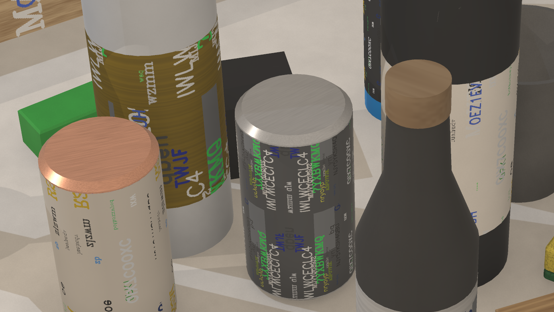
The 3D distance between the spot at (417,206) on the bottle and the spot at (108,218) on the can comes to 0.19 m.
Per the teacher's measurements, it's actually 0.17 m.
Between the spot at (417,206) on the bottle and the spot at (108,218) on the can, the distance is 0.17 m.
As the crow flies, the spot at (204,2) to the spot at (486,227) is 0.18 m.
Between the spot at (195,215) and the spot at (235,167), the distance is 0.07 m.
